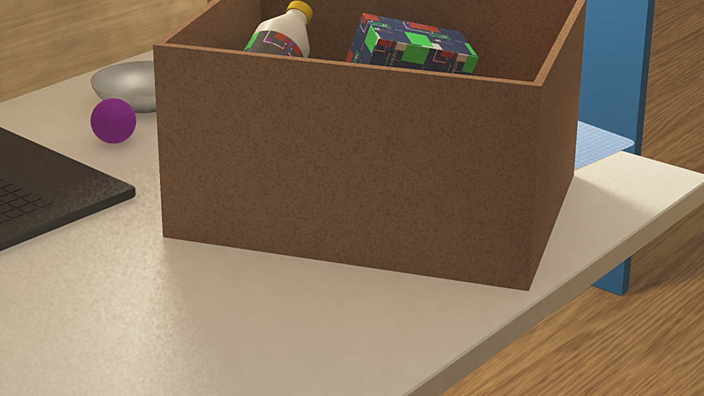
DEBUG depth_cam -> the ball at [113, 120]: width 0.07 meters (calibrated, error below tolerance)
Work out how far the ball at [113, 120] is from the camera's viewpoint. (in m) around 2.22 meters
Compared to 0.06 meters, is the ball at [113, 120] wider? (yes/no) yes
